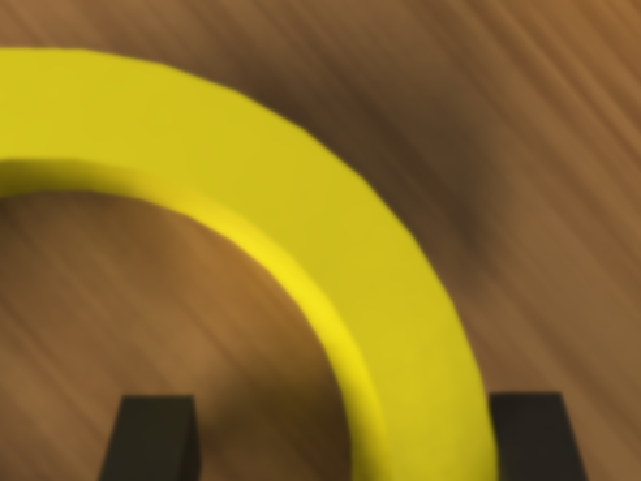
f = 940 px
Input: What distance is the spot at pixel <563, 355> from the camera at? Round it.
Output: Approximately 13 cm
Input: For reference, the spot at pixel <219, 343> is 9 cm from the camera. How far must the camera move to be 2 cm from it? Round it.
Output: 7 cm
